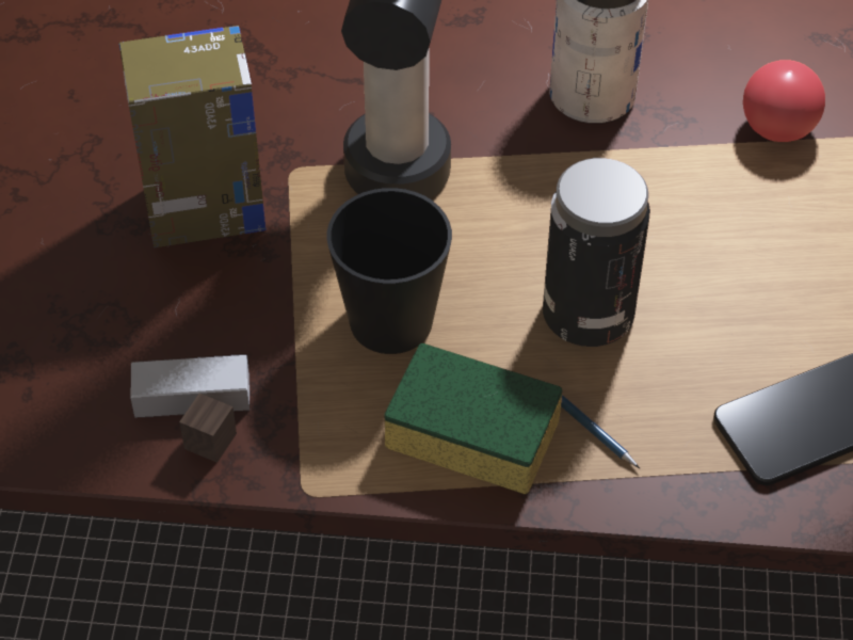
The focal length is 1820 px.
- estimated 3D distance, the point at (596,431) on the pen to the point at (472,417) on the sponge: 0.1 metres
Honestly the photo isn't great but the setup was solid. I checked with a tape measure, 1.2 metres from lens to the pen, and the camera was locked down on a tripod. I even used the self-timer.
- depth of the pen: 1.2 metres
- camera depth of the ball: 1.33 metres
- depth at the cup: 1.25 metres
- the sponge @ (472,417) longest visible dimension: 0.1 metres
